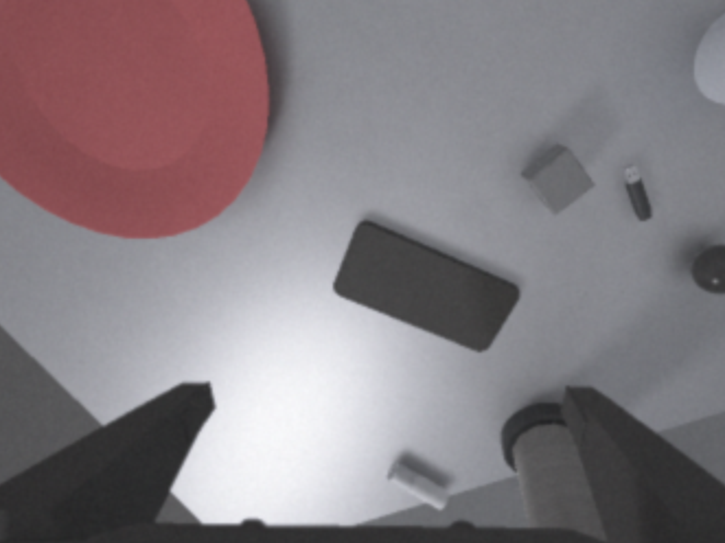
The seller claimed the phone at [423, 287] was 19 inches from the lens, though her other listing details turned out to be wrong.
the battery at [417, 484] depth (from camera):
17 inches.
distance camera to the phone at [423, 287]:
14 inches.
